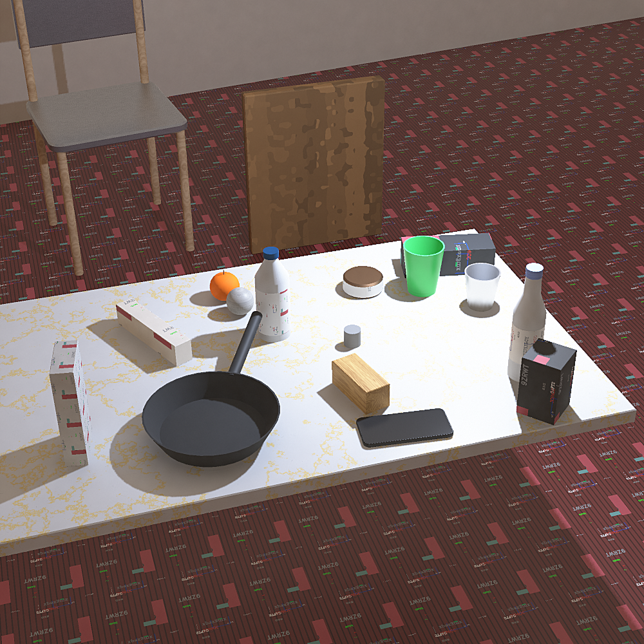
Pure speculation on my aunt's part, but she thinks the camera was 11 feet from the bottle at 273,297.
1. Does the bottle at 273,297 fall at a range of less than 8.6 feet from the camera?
yes
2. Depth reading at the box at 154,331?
approximately 7 feet
